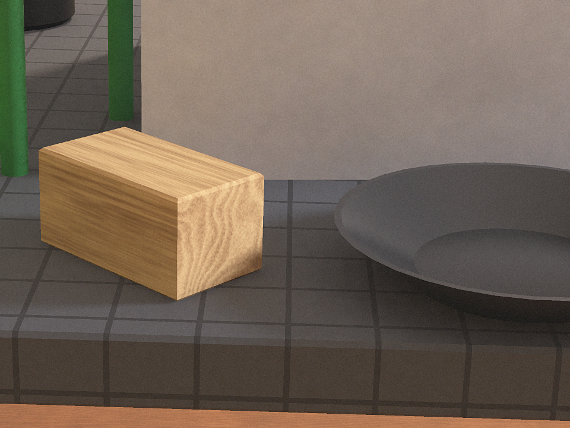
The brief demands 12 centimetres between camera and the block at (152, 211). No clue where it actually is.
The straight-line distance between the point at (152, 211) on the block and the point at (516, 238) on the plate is 16.4 centimetres.
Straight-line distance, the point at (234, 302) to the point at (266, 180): 14.2 centimetres.
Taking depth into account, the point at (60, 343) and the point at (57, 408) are 173.6 centimetres apart.
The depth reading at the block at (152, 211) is 54.7 centimetres.
